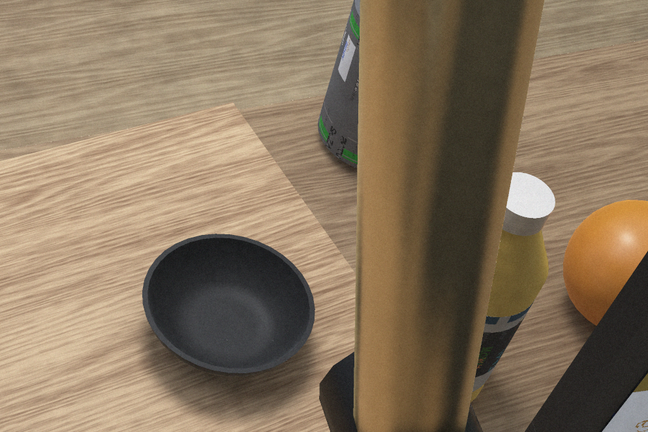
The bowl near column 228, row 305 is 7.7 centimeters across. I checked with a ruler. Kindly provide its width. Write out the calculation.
Physical span ≈ 7.7 cm (your figure)
Answer: 7.7 cm
